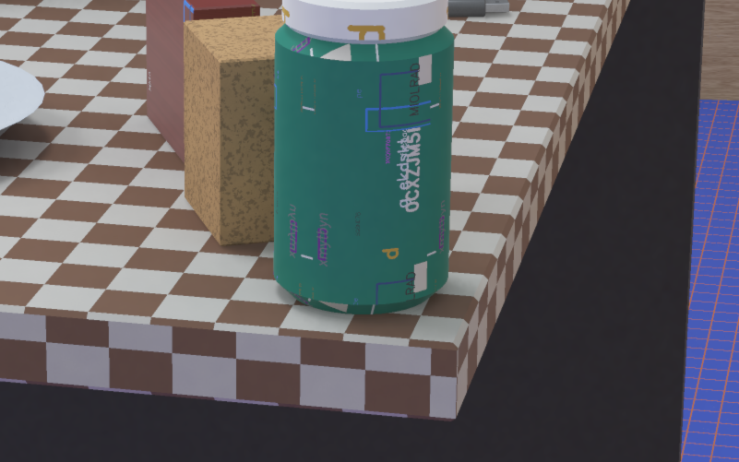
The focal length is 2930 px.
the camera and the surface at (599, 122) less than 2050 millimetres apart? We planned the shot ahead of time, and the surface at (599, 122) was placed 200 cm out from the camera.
Yes
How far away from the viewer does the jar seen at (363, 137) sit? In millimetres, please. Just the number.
997
